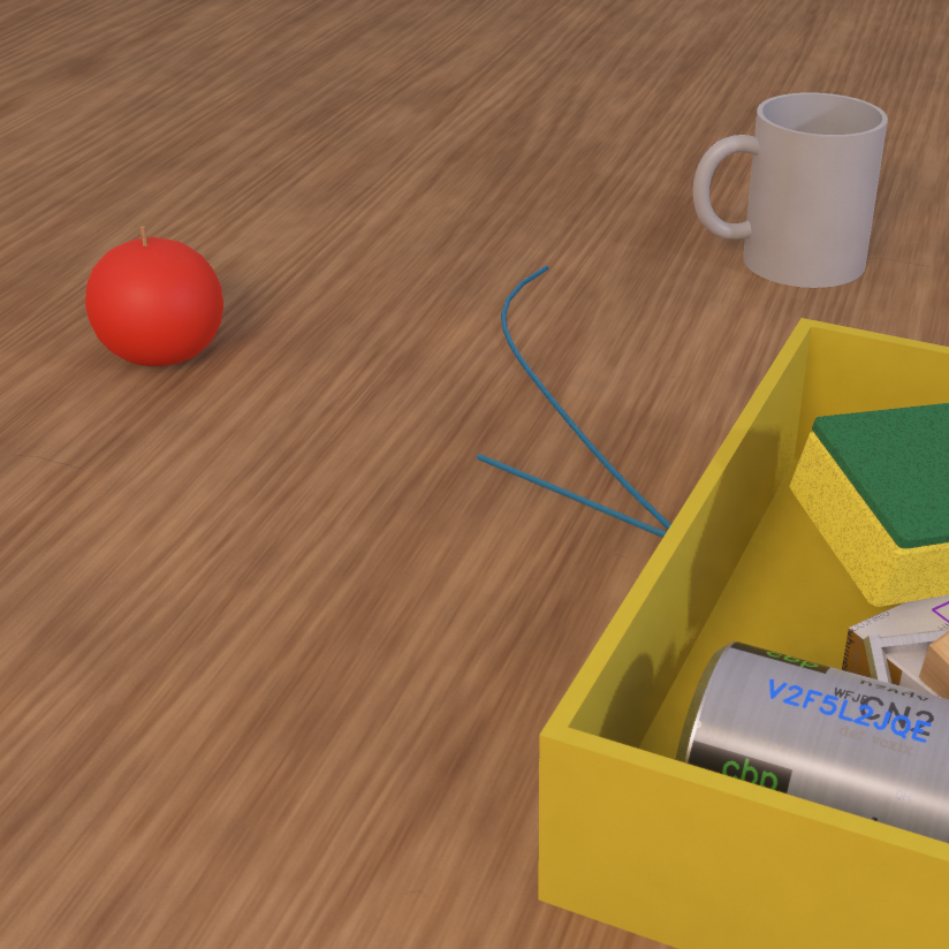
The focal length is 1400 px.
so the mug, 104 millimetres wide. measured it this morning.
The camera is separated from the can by 419 millimetres.
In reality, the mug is 104 millimetres wide.
